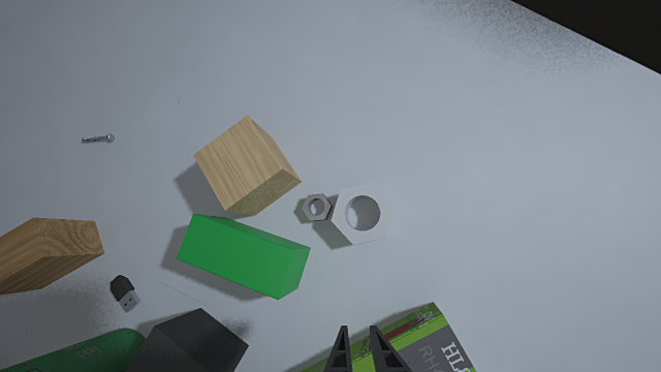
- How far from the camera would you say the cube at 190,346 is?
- 0.183 m
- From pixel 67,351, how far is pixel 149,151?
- 0.156 m
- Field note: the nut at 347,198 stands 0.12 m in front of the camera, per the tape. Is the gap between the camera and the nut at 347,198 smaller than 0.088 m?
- no
